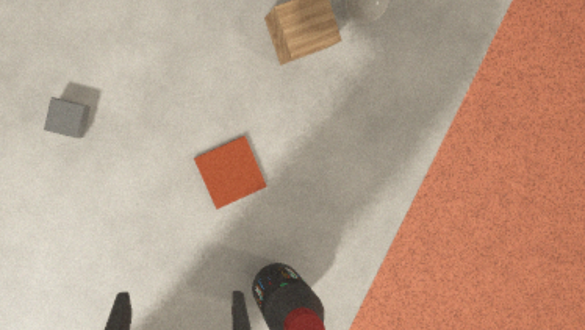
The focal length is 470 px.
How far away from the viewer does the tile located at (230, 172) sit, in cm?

About 43.6cm

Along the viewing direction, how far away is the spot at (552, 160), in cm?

About 157cm

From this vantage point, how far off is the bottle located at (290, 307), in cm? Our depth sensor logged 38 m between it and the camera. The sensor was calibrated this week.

It looks closer to 38cm, so I'd double-check that 38 m.

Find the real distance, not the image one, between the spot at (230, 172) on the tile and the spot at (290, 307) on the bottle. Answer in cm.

About 13.3cm

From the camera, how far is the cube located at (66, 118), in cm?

About 37.5cm

